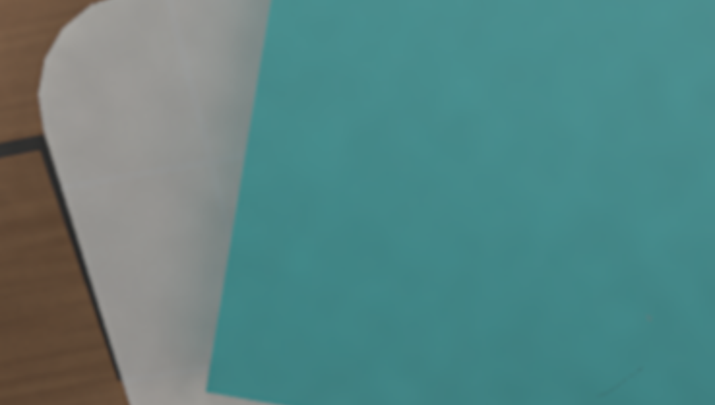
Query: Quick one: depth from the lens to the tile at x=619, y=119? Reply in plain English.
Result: Close to 10.8 centimeters.
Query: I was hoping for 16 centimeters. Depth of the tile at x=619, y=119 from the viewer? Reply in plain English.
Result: That's 10.8 centimeters.
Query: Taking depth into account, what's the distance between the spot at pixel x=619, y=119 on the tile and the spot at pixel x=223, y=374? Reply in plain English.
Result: Roughly 4.7 centimeters in a straight line.
